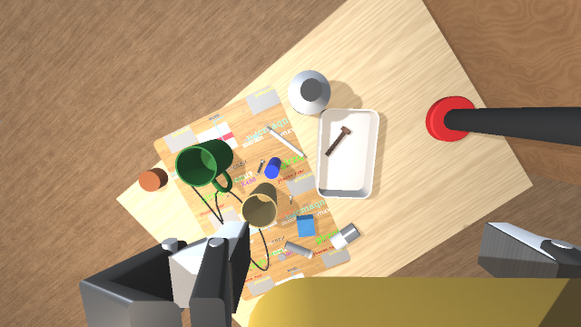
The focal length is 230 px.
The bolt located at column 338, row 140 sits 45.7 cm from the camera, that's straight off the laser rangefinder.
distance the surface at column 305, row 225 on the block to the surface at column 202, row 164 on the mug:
25.2 cm
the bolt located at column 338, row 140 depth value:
45.7 cm
